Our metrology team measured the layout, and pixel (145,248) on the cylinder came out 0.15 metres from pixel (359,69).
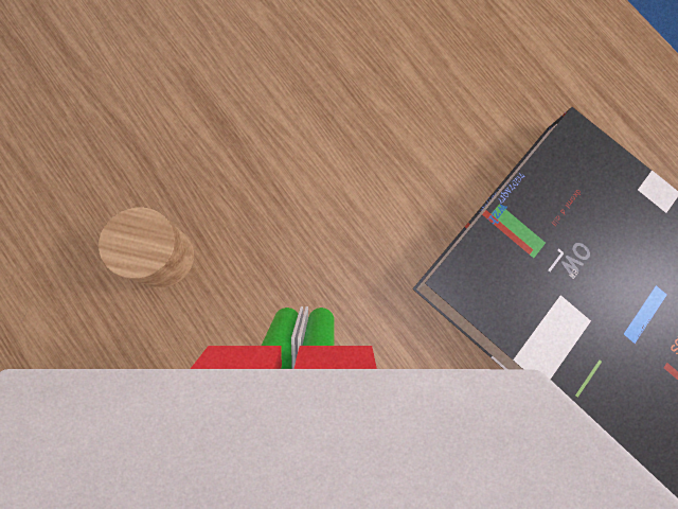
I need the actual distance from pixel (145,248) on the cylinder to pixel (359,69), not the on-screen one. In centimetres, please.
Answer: 15 centimetres
